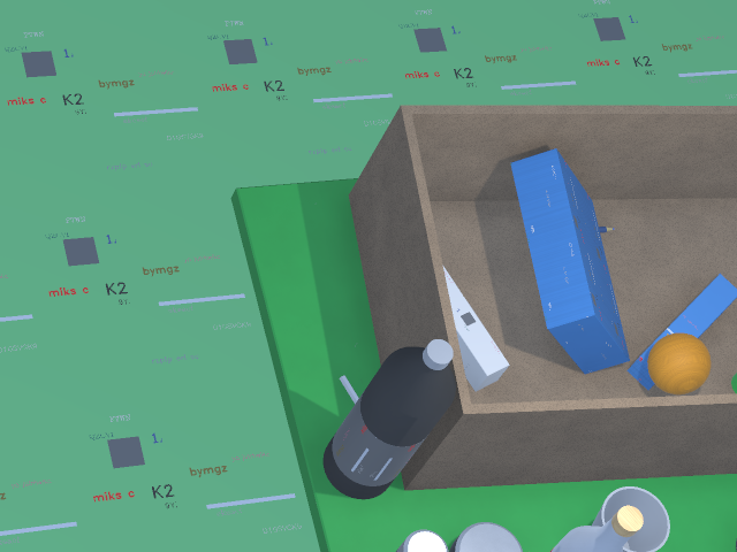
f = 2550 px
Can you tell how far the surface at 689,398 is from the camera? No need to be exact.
about 10 ft

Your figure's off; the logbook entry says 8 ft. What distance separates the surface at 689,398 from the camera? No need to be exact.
8 ft

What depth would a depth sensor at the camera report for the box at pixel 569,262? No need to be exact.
about 8 ft

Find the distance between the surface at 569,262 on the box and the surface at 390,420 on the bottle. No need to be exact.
about 1 ft

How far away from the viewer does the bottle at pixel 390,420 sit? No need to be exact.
about 8 ft

